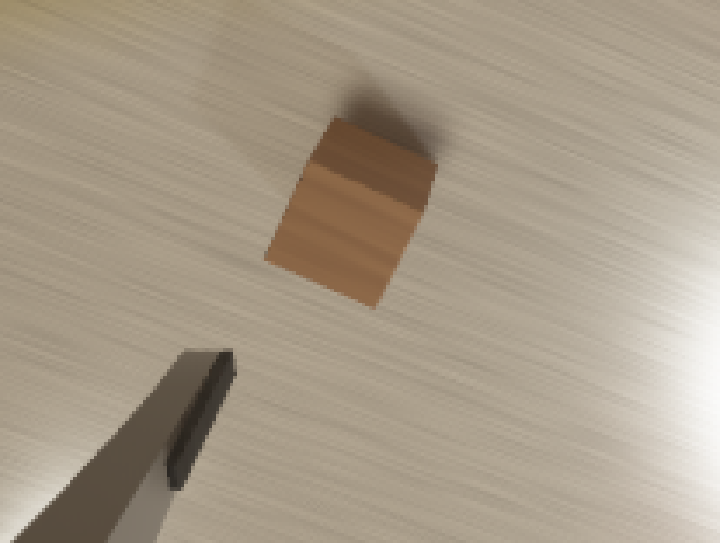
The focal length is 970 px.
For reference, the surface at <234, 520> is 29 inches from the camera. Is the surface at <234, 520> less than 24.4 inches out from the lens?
no

